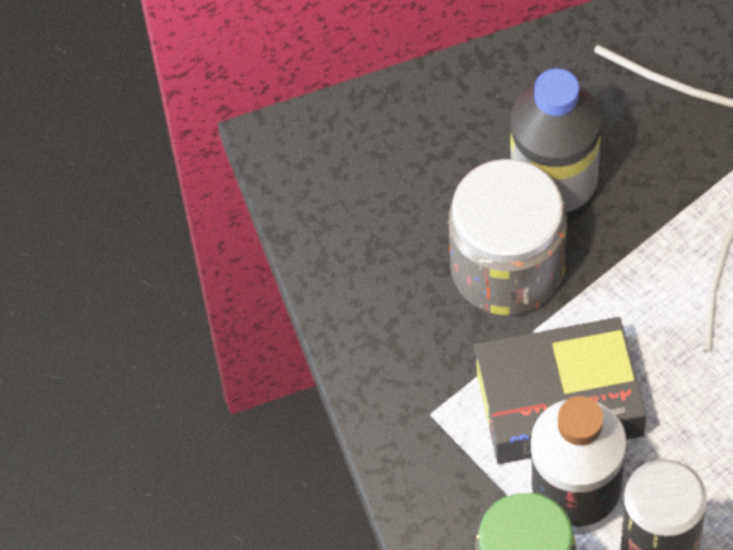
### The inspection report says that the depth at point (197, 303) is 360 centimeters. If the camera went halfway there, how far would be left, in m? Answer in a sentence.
Going by the figure you gave, it's 1.8 m.

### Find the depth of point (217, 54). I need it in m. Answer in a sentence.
The camera is 2.81 m from point (217, 54).

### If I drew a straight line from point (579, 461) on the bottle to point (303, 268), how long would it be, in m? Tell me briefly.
0.35 m

